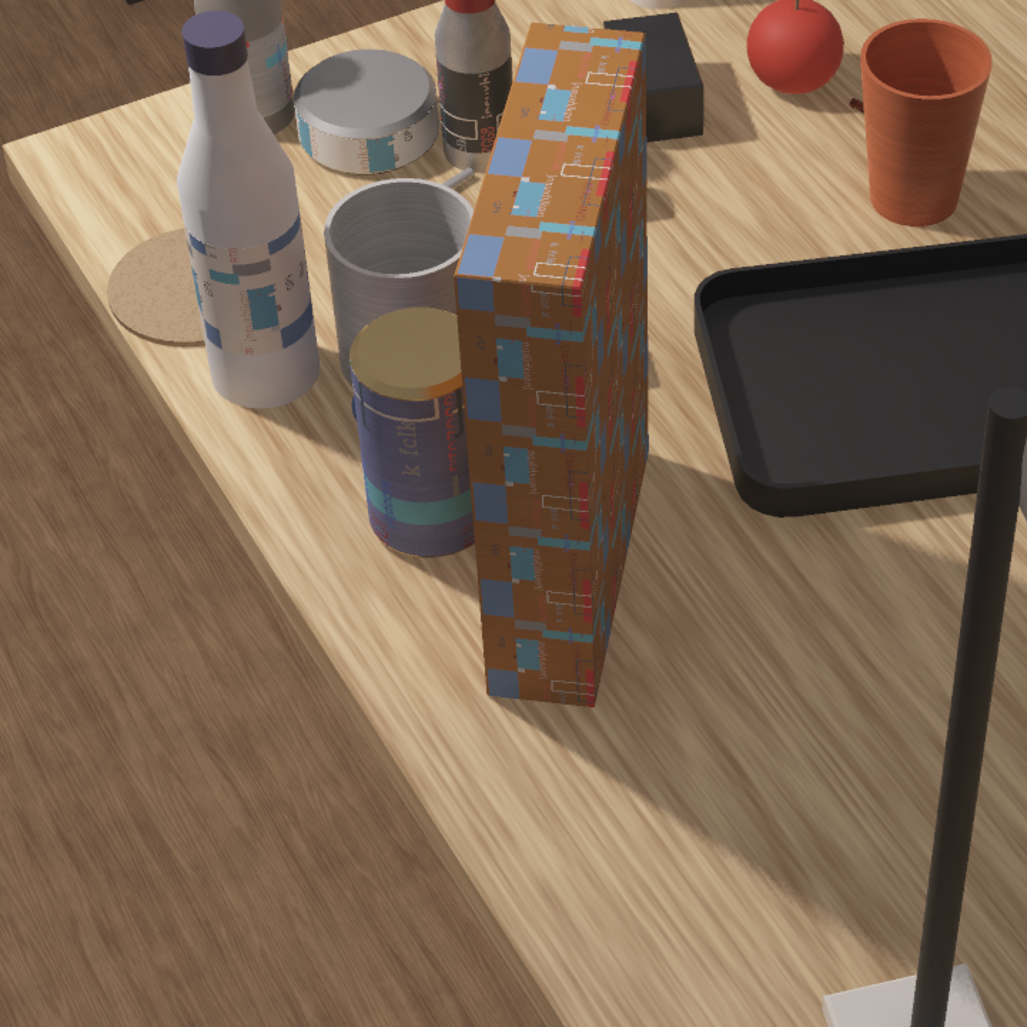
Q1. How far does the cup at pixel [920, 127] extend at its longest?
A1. 11.8 cm

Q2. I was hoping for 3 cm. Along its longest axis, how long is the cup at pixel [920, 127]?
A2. 11.8 cm

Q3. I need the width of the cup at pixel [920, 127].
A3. 6.4 cm

